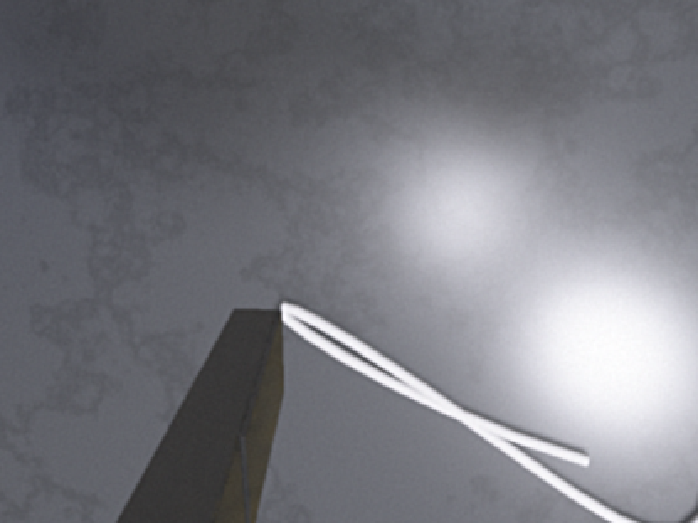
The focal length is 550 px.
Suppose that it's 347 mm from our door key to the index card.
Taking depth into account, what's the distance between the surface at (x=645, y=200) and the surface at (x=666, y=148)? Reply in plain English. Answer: The vector from the surface at (x=645, y=200) to the surface at (x=666, y=148) has a length of 19 mm.
